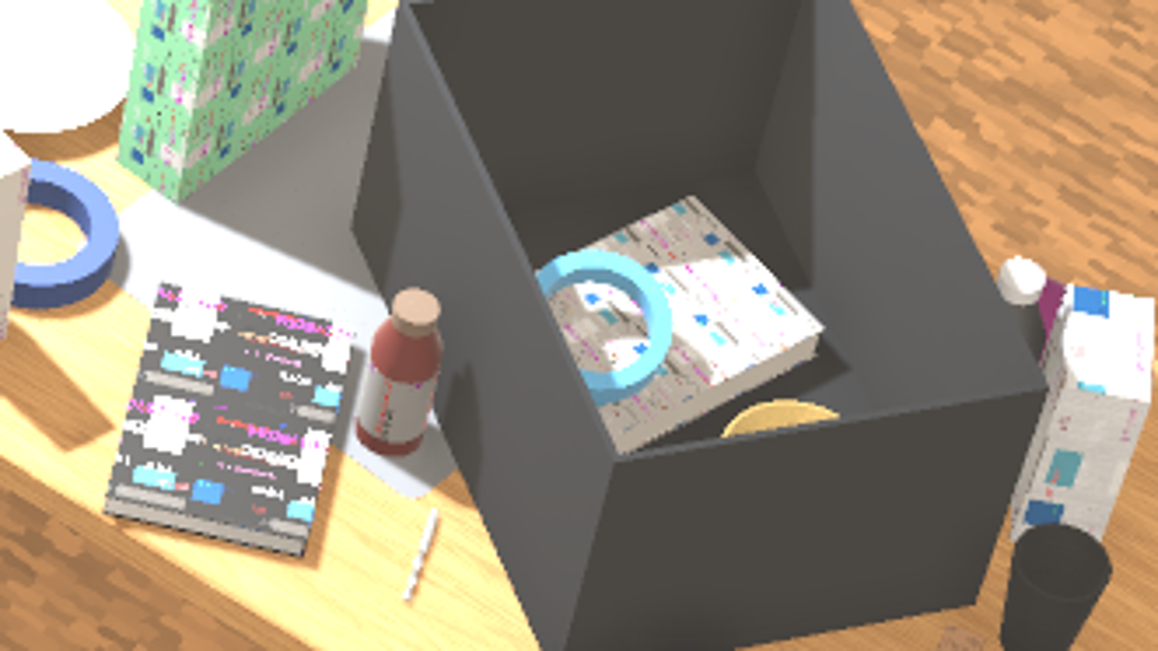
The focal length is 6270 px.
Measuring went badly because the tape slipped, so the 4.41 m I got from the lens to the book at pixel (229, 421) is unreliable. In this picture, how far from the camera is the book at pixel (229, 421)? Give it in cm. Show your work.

Real size ≈ 12.8 cm
Edge pixels: (131, 397), (326, 442)
Size in pixels = sqrt((326 - 131)^2 + (442 - 397)^2) = 200 px
Distance from the camera = focal length * real size / size in pixels = 6270 * 12.8 / 200 = 401.3 cm
